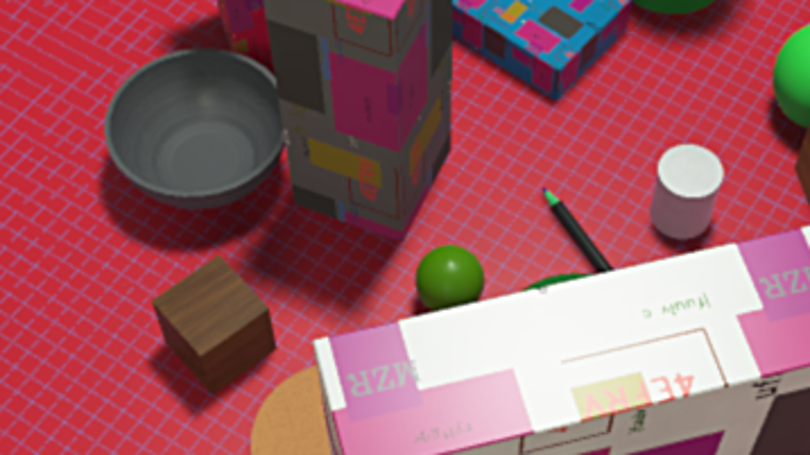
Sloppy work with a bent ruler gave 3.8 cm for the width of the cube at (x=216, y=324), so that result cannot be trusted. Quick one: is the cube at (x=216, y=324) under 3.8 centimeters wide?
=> Nope
